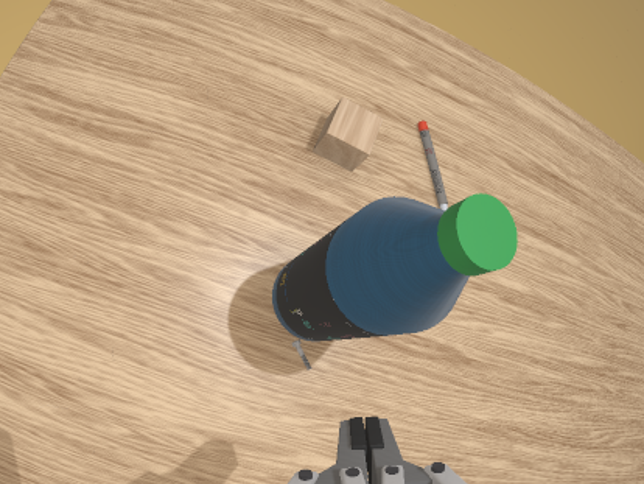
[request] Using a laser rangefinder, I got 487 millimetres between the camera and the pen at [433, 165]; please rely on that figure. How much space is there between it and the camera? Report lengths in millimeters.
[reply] 487
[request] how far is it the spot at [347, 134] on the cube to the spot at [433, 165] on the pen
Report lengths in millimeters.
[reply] 121
